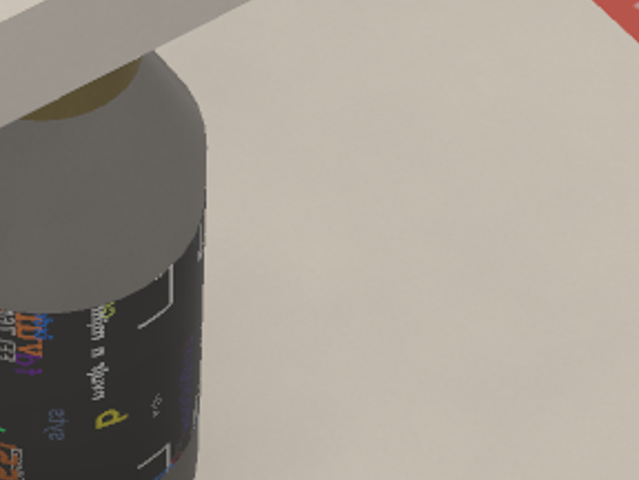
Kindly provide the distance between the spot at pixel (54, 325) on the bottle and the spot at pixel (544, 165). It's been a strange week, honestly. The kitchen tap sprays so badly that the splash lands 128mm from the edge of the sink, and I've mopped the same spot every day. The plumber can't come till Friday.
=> 139mm.
